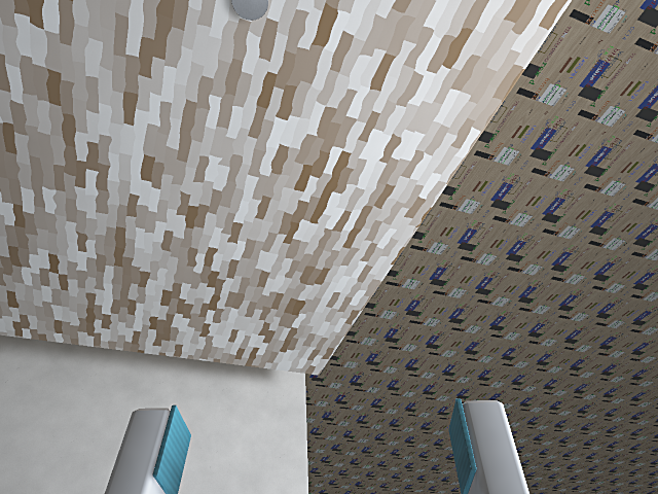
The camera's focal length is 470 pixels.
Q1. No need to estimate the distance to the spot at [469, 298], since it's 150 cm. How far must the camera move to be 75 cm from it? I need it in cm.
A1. 75

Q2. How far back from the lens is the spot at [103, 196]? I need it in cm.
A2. 31

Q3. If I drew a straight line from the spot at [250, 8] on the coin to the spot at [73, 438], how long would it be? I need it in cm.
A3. 41

